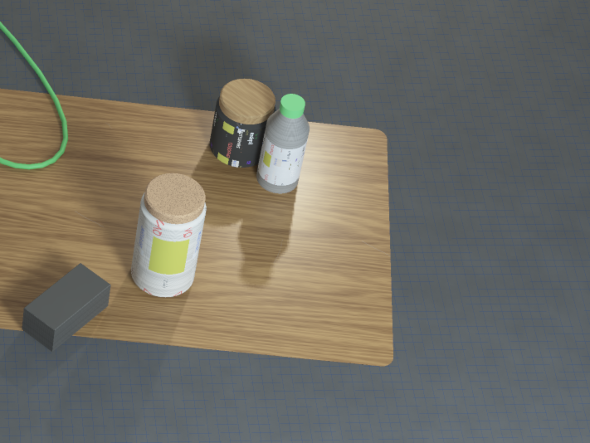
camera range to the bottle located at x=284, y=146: 2.86 meters
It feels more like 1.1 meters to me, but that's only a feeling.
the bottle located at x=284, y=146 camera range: 2.86 meters
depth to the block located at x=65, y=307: 2.69 meters
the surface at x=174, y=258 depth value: 2.72 meters
